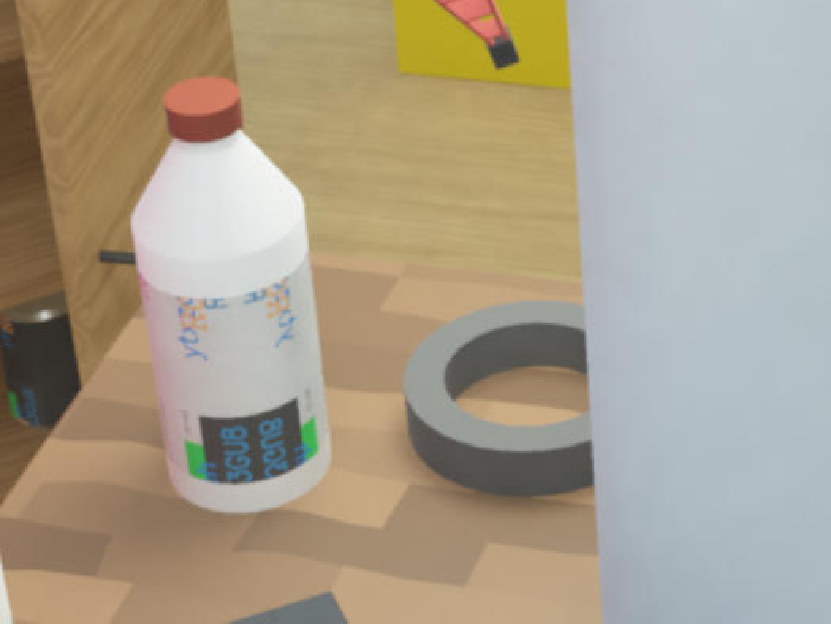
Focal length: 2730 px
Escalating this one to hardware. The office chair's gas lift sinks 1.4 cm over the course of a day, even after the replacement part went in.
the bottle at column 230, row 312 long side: 19 cm
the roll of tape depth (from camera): 114 cm
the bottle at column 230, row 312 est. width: 7 cm
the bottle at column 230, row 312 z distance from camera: 109 cm
